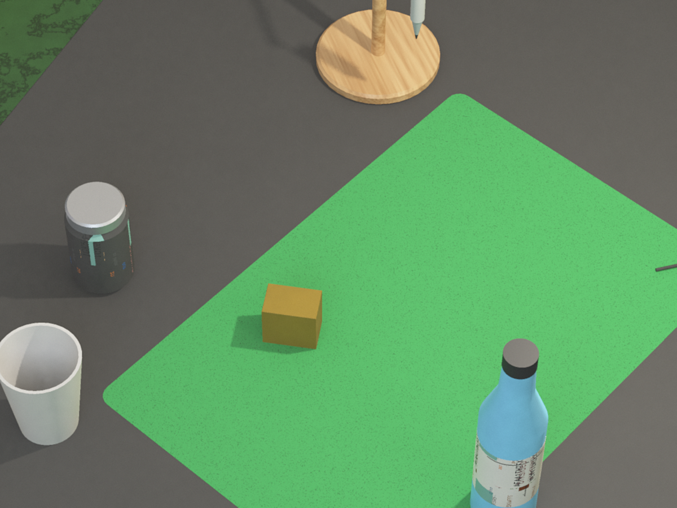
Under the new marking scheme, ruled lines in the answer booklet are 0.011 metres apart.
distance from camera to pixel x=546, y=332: 2.1 metres.
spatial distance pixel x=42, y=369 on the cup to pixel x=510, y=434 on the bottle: 0.5 metres.
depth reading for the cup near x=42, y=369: 2 metres.
